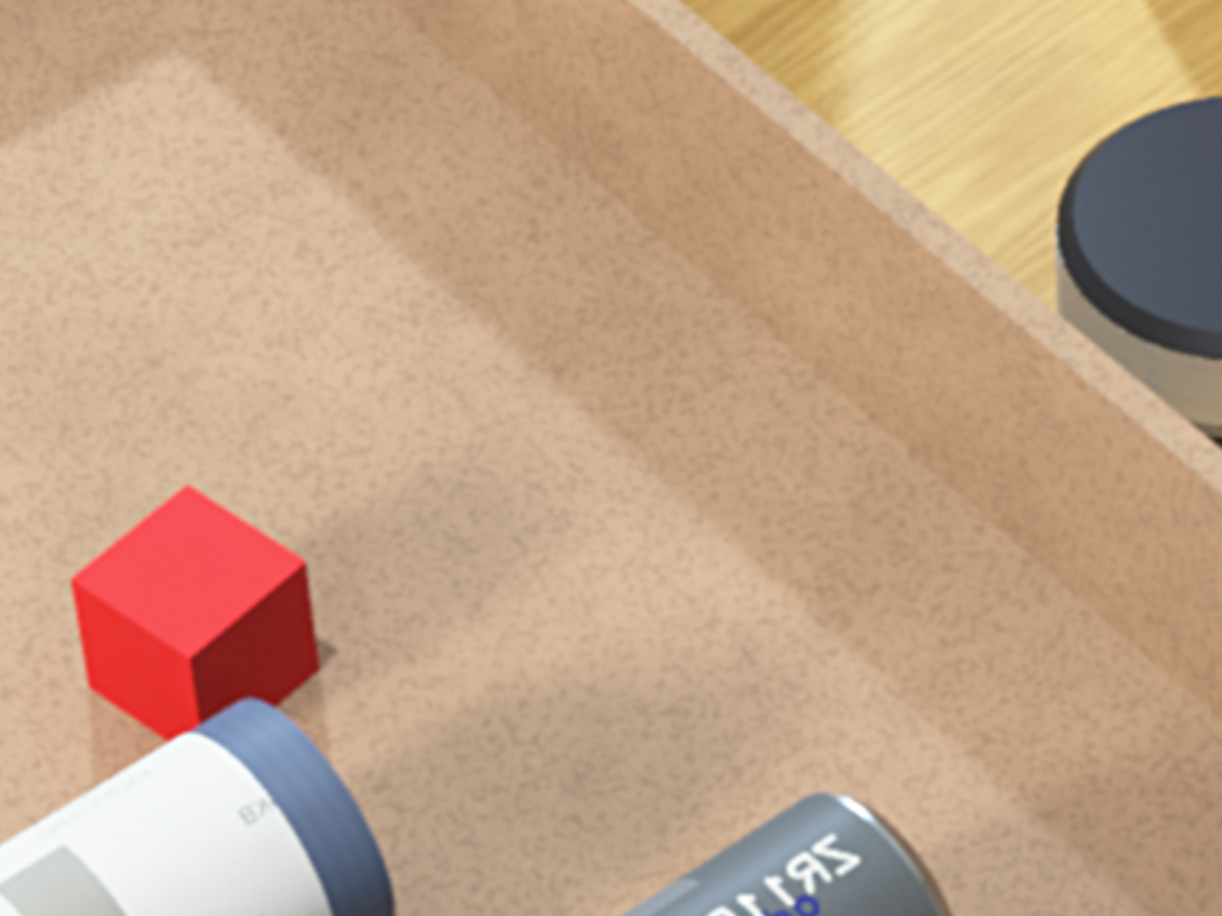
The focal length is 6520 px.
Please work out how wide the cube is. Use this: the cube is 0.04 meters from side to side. 0.04 meters
